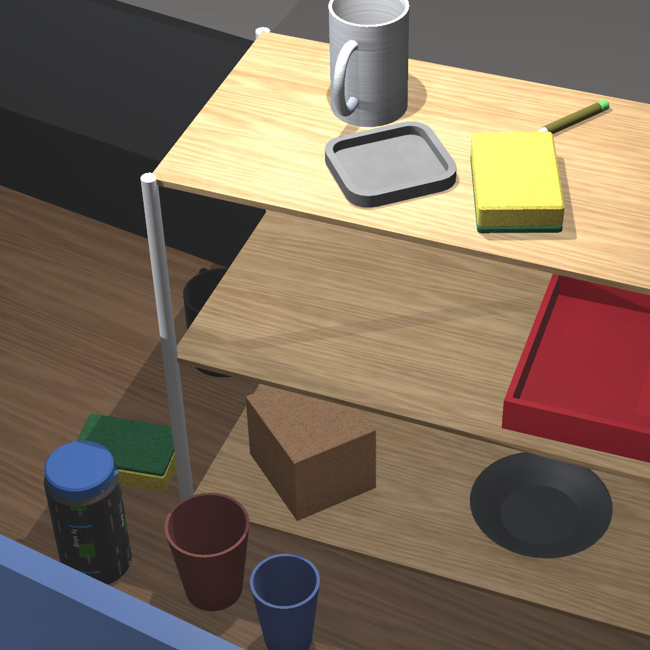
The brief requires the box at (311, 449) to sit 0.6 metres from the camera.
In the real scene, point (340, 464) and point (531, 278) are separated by 0.3 metres, point to point.
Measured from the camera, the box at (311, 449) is 1.6 metres away.
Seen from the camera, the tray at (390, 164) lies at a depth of 1.4 metres.
